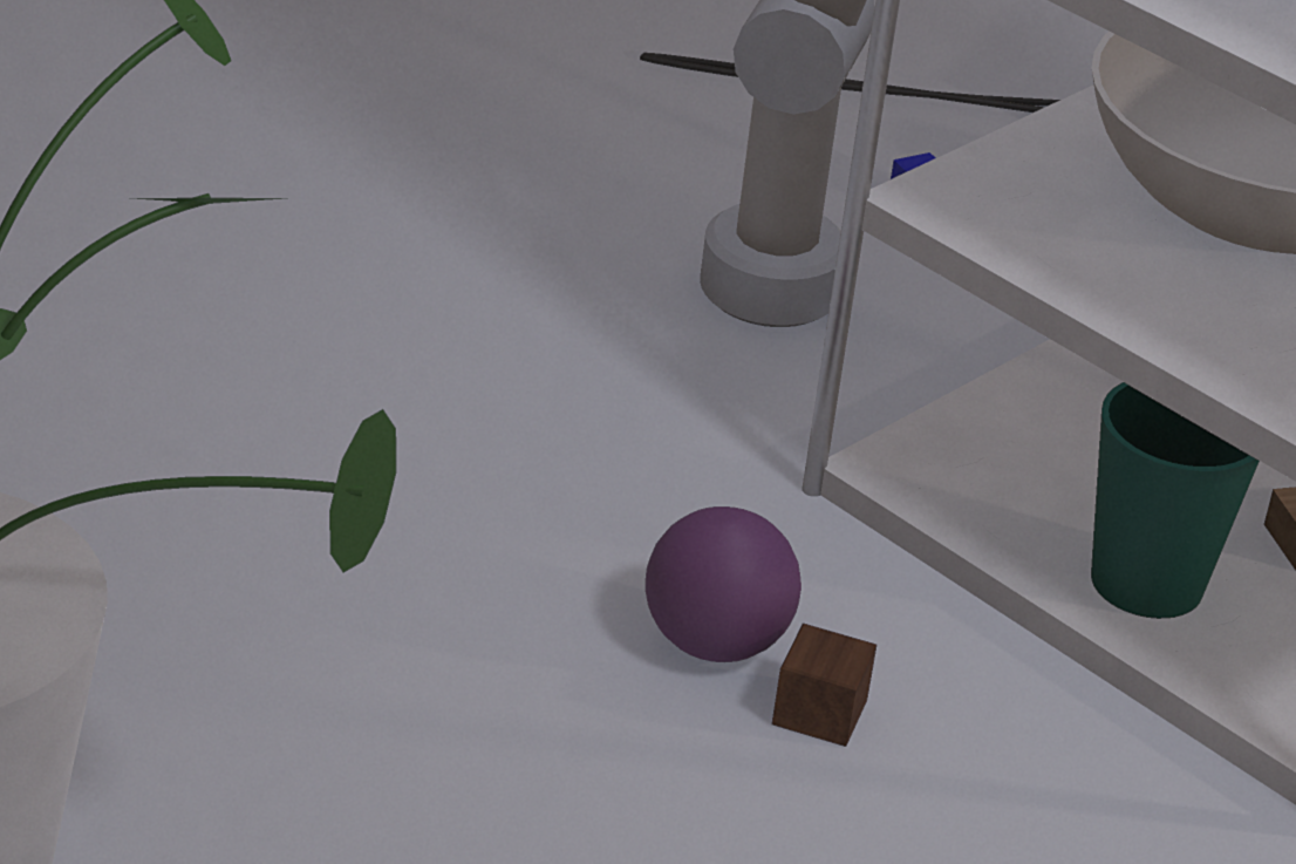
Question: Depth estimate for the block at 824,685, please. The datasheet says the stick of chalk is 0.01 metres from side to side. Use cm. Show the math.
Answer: Physical size ≈ 3.9 cm
Edge pixels: (779, 671), (868, 697)
Apparent size = √((868 − 779)² + (697 − 671)²) = 93 px
Focal length ≈ 3200 px
Distance from the camera = focal length × physical size ÷ apparent size = 3200 × 3.9 ÷ 93 = 134.2 cm
